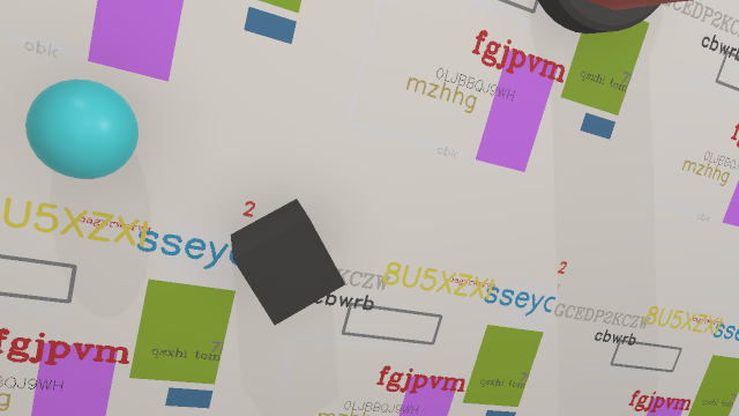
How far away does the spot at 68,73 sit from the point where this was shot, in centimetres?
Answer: 23.7 centimetres.
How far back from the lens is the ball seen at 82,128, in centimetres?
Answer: 20.6 centimetres.
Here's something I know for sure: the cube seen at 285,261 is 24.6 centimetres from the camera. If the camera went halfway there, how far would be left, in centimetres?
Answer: 12.3 centimetres.
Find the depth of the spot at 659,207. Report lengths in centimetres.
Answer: 35.4 centimetres.
